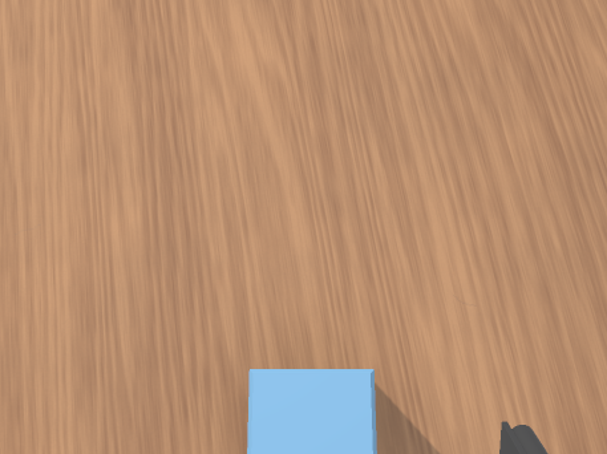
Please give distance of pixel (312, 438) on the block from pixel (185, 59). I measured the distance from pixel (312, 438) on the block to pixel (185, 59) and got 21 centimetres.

21 centimetres.

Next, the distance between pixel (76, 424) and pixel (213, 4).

23.1 centimetres.

